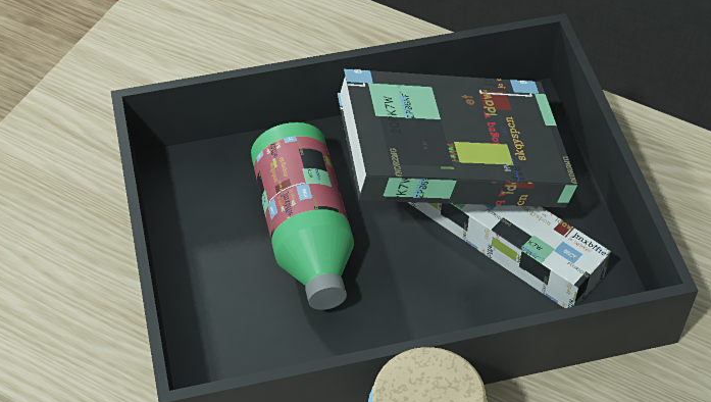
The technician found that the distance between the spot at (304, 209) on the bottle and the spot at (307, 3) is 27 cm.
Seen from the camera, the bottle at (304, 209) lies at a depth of 84.1 cm.
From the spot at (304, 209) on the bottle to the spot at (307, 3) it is 27 cm.
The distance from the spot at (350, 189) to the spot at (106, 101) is 21.4 cm.
